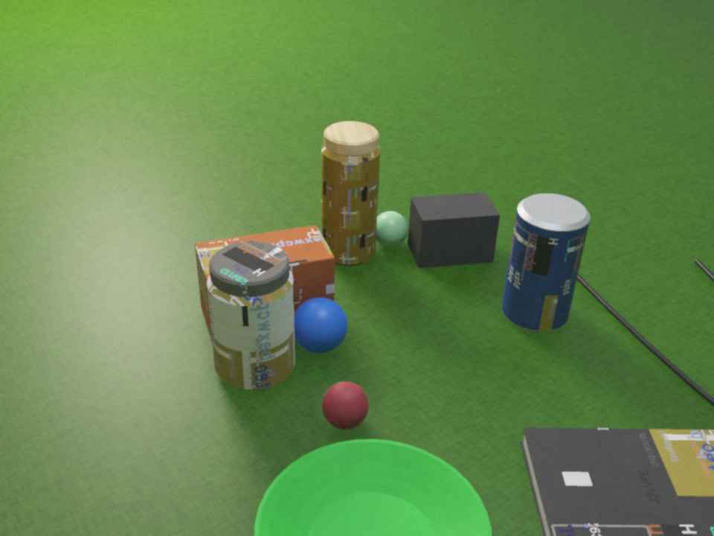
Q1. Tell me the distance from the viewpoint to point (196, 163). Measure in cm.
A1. 106.1 cm.

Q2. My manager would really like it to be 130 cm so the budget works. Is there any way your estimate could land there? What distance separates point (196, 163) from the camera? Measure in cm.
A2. 106.1 cm.

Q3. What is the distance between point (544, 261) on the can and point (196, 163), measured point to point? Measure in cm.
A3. 52.4 cm.

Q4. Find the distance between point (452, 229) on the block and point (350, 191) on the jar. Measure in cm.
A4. 12 cm.

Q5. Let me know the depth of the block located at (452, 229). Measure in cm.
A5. 84.7 cm.

